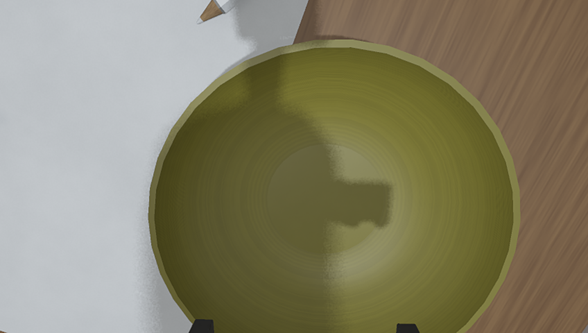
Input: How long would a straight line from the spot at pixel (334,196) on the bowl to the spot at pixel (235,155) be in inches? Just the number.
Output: 2.5
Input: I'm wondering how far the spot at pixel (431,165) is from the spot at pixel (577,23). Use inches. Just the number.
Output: 4.1
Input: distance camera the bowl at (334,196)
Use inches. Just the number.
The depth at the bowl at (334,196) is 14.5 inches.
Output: 14.5
